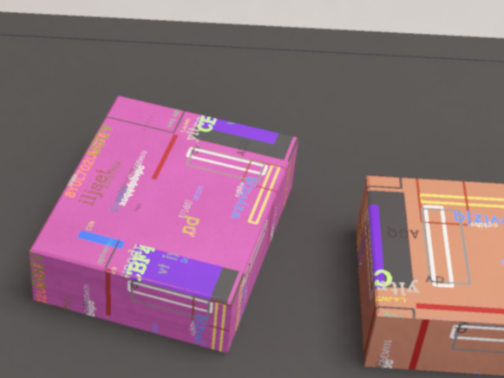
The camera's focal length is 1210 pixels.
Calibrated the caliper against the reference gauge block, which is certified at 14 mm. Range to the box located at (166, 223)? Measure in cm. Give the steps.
Real size ≈ 7.5 cm
Endpoints: (63, 190), (267, 247)
Size in pixels = √((267 - 63)² + (247 - 190)²) = 212 px
Depth = focal length · real size / size in pixels = 1210 · 7.5 / 212 = 42.8 cm
